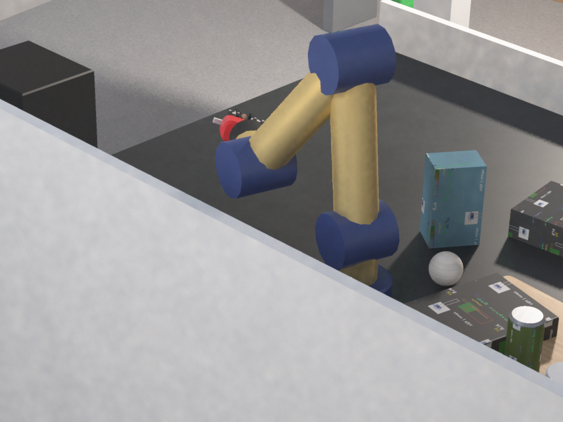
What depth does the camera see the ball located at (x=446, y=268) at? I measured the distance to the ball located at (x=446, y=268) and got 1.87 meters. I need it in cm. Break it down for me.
Depth ≈ 187.0 cm, as given
Answer: 187.0 cm
